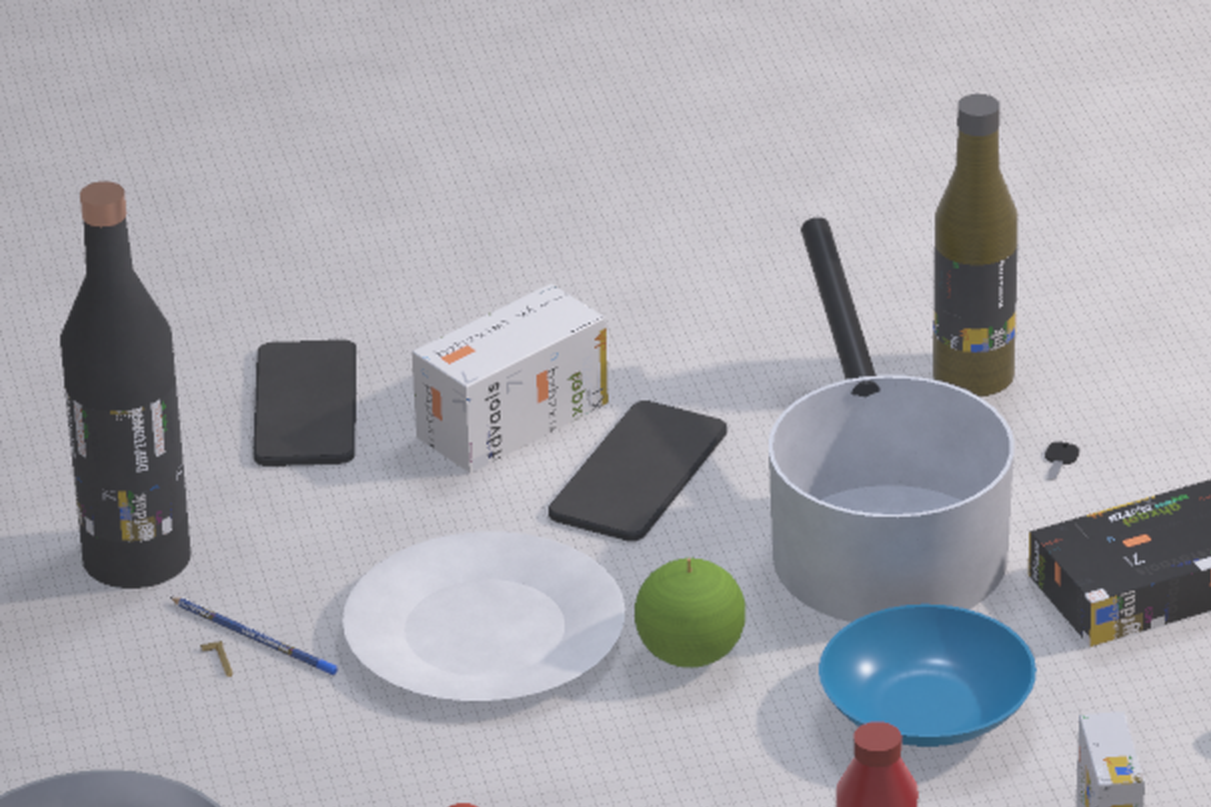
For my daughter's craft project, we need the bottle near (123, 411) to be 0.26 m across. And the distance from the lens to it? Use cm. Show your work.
True size ≈ 7.4 cm
Opposite edges: (64, 390), (174, 379)
Size in the image = √((174 - 64)² + (390 - 379)²) = 111 px
Focal length ≈ 5430 px
Depth = focal length · true size / size in the image = 5430 · 7.4 / 111 = 362.0 cm
